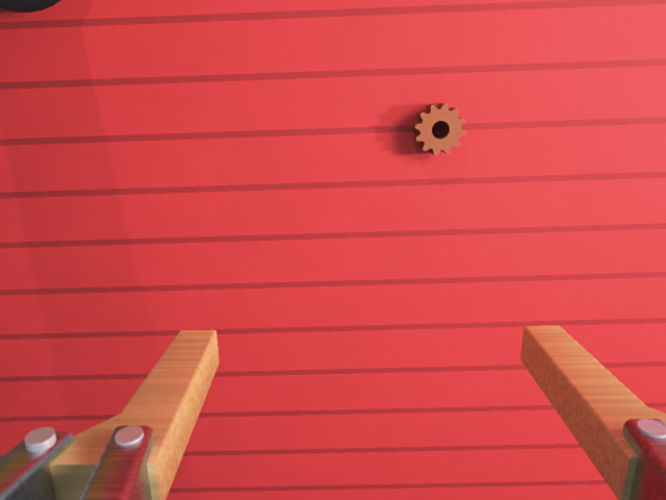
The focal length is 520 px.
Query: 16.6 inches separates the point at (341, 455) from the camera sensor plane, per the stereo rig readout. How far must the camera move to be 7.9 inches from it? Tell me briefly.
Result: Going by the figure you gave, it's 8.7 inches.
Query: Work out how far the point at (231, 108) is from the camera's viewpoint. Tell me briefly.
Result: Seen from the camera, the point at (231, 108) lies at a depth of 13.5 inches.
